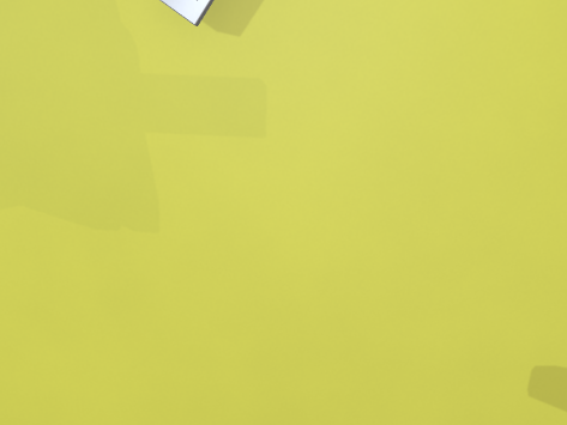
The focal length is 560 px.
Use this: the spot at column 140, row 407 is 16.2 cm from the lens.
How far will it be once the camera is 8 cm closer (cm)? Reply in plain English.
That comes to 8.2 cm.

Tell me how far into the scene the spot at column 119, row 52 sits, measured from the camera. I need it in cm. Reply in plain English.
Seen from the camera, the spot at column 119, row 52 lies at a depth of 13.7 cm.

